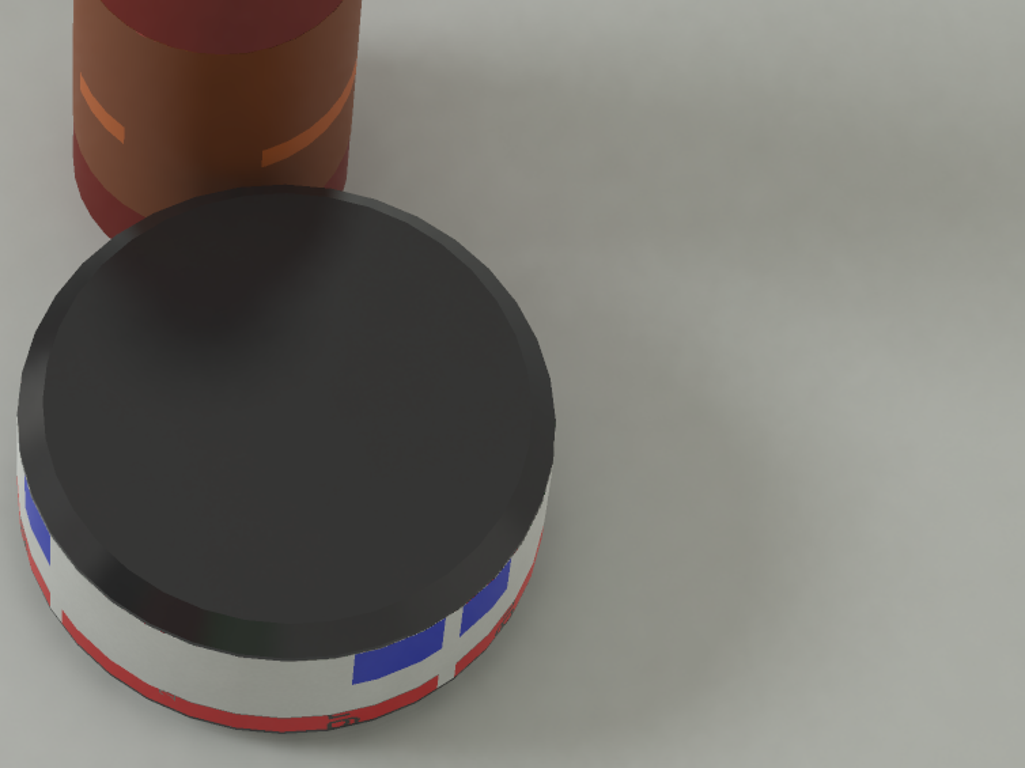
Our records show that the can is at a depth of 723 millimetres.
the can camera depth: 723 millimetres
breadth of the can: 64 millimetres
